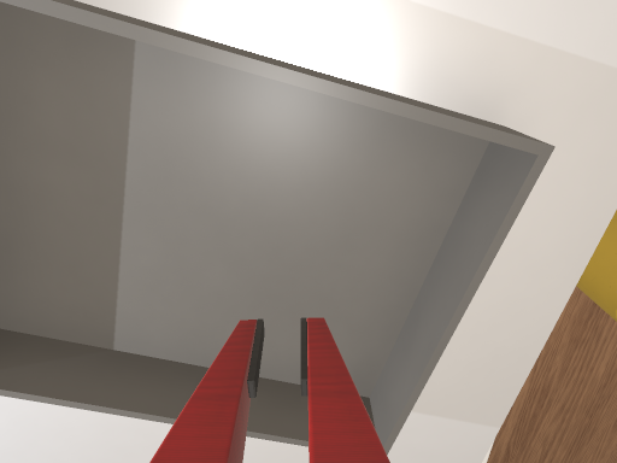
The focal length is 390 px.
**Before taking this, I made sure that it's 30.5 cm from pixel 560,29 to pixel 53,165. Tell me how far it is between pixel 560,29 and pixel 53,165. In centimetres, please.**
Going straight from pixel 560,29 to pixel 53,165 covers 30.5 cm.

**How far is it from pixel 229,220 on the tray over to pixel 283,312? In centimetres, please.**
The segment joining pixel 229,220 on the tray and pixel 283,312 has a length of 8.3 cm.

